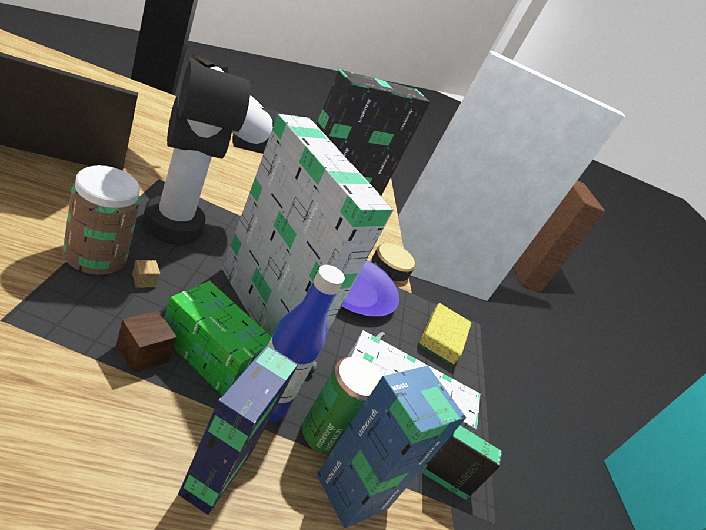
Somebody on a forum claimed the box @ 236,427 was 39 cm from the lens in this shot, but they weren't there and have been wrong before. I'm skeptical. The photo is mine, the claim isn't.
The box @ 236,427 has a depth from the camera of 50 cm.
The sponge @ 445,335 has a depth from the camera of 94.3 cm.
